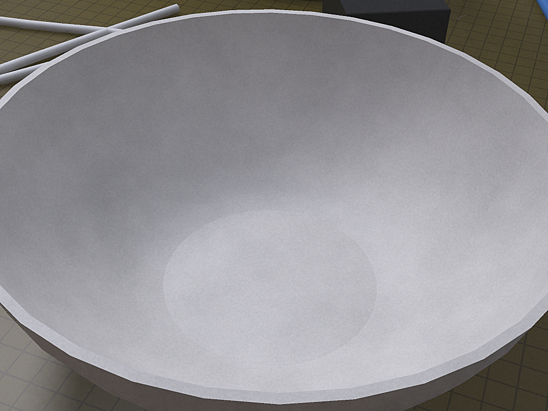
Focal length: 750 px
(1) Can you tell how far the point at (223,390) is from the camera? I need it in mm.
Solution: 167
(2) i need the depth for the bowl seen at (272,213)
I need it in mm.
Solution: 306
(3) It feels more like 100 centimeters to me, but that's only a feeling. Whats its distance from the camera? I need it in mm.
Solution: 306
